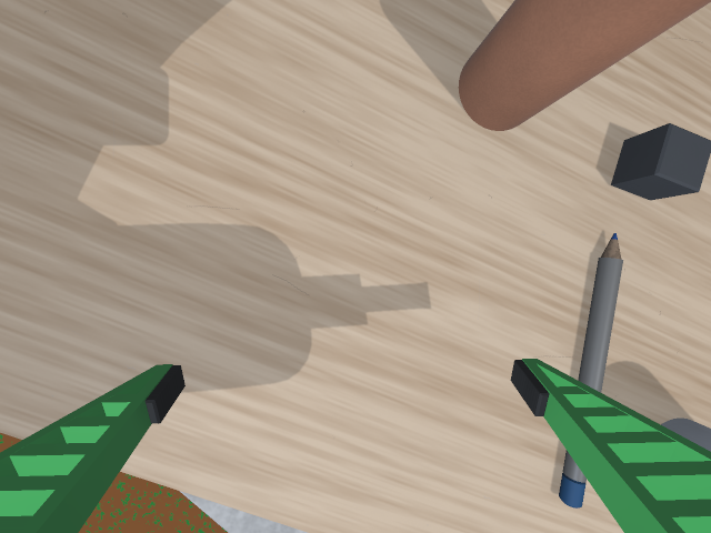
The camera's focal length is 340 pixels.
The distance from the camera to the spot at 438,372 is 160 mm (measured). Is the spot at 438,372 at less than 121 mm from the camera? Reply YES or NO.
NO

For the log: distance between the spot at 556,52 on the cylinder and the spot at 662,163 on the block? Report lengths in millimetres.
about 83 mm

